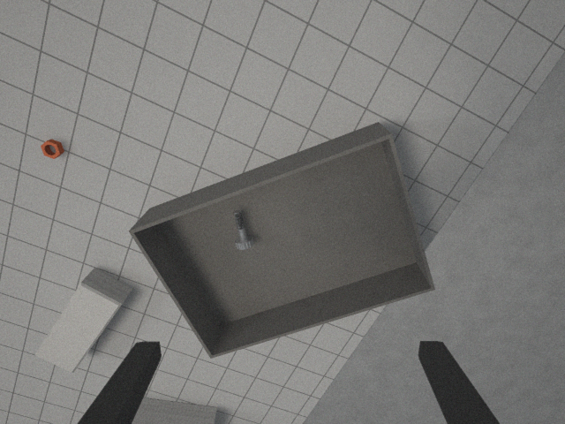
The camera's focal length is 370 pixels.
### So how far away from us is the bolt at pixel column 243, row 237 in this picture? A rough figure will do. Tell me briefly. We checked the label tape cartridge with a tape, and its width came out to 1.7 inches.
Measured from the camera, the bolt at pixel column 243, row 237 is 9 inches away.

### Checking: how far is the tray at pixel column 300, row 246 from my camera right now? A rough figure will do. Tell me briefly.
The tray at pixel column 300, row 246 has a depth from the camera of 10 inches.

